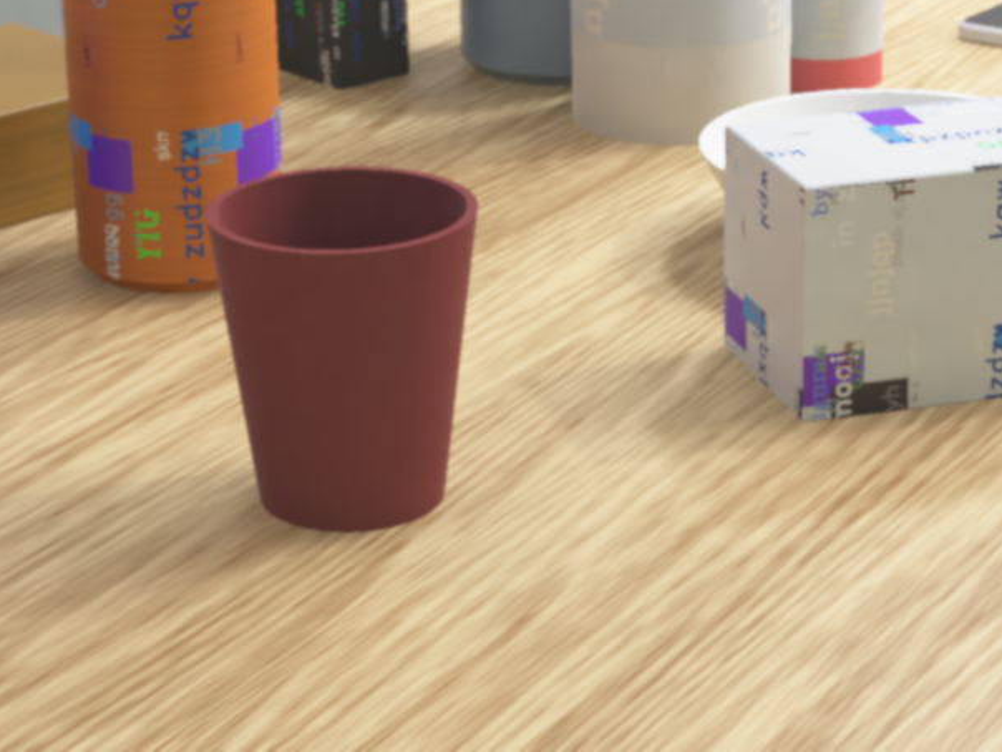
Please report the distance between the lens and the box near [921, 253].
85.3 centimeters.
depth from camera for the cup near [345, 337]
77.6 centimeters.
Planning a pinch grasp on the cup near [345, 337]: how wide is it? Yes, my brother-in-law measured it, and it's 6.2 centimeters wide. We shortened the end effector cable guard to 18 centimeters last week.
6.2 centimeters.
